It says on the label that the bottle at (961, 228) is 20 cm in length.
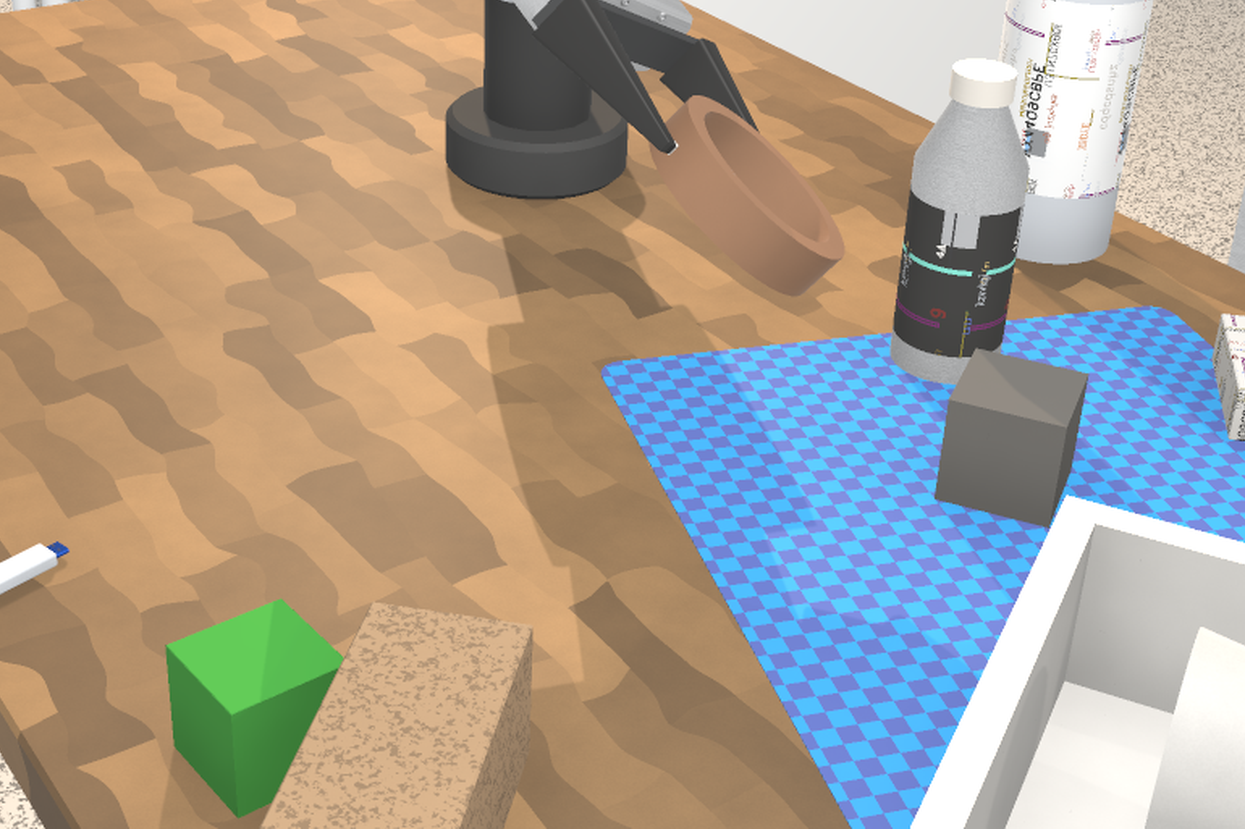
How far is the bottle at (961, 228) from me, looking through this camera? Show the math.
Physical size ≈ 20.0 cm (given)
Edges: (943, 381), (985, 61)
Size in pixels = √((985 - 943)² + (381 - 61)²) = 323 px
Focal length ≈ 1880 px
Distance from the camera = focal length × physical size / size in pixels = 1880 × 20.0 / 323 = 116.4 cm
